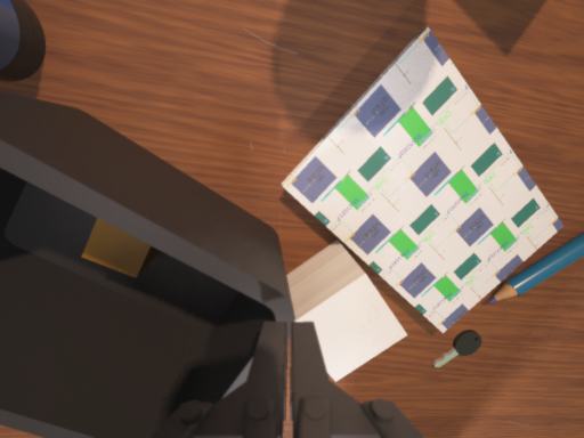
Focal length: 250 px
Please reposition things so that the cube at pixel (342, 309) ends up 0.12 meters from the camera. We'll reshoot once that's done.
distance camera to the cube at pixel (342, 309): 0.138 meters
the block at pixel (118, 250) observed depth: 0.134 meters
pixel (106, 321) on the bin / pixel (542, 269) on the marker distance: 0.314 meters
